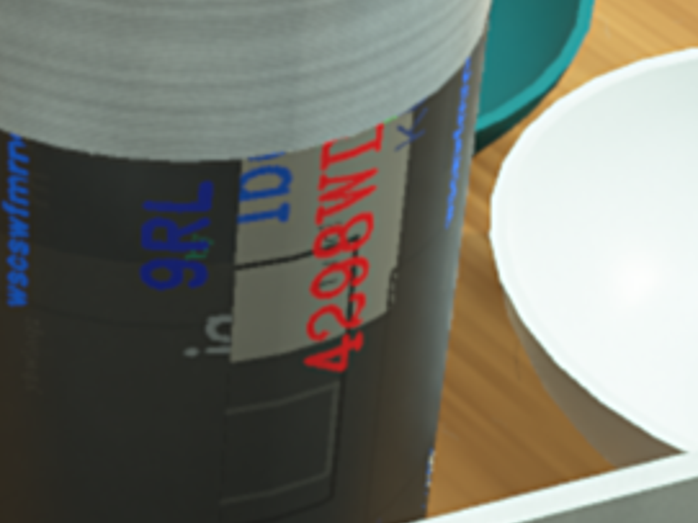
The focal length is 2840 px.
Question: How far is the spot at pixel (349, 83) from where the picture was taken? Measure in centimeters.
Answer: 35.6

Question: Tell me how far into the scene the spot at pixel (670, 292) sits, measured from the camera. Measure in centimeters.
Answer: 57.8

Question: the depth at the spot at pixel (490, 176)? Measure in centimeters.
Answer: 61.6

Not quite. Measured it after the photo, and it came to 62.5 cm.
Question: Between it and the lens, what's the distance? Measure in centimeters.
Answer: 62.5

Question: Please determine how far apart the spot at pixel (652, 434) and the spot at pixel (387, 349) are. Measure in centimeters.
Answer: 10.9

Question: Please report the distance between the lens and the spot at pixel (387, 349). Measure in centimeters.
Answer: 40

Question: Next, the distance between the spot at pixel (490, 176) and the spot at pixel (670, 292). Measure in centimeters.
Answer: 5.8

